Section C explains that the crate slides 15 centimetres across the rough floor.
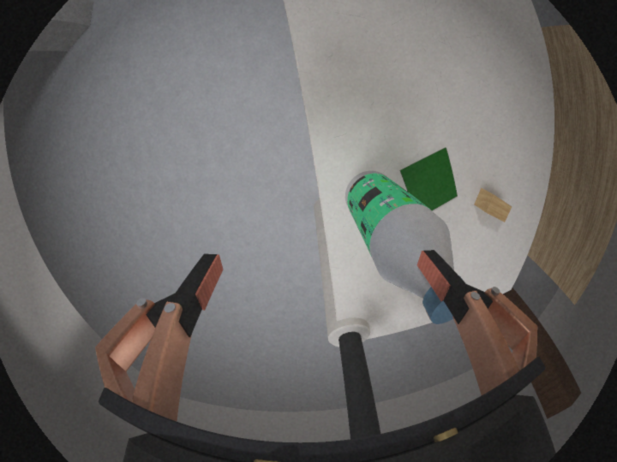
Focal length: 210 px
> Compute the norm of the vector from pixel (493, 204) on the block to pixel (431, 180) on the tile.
The Euclidean distance from pixel (493, 204) on the block to pixel (431, 180) on the tile measures 12.2 centimetres.
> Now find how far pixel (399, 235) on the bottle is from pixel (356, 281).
In the real scene, pixel (399, 235) on the bottle and pixel (356, 281) are separated by 22 centimetres, point to point.
